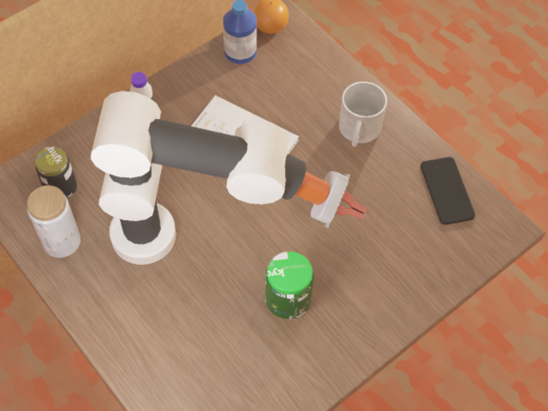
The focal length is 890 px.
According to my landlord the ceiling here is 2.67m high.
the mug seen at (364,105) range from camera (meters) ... 1.85
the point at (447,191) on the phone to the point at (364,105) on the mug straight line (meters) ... 0.25
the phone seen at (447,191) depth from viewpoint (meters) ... 1.75
